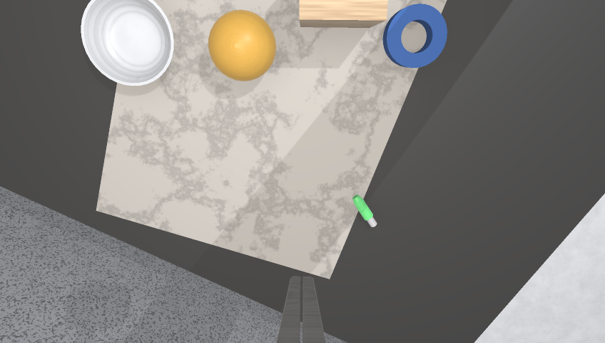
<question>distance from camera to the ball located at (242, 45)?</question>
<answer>31.9 centimetres</answer>
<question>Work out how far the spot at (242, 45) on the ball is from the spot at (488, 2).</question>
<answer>26.1 centimetres</answer>
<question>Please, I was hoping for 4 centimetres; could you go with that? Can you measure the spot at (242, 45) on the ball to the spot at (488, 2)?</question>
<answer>26.1 centimetres</answer>
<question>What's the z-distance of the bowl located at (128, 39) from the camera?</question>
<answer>37.7 centimetres</answer>
